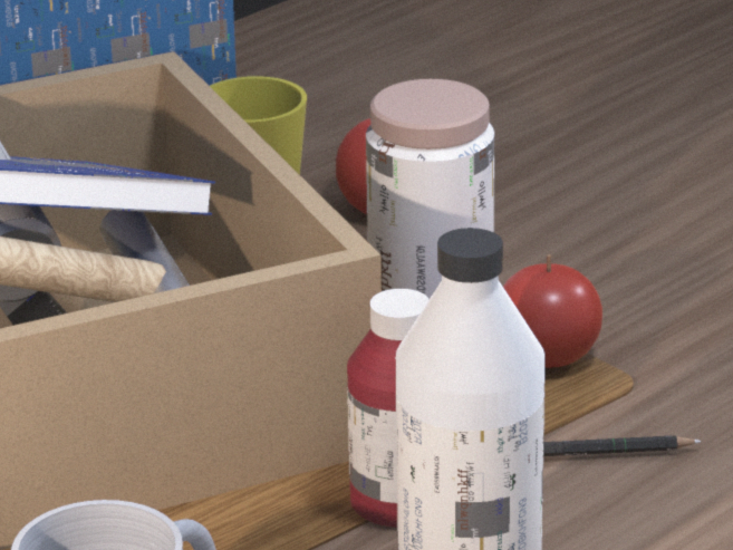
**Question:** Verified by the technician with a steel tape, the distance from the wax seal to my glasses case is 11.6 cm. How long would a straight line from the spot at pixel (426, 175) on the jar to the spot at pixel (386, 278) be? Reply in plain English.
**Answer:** About 7.5 cm, straight-line.

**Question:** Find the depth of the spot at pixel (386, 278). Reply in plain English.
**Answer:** 151 cm, roughly.

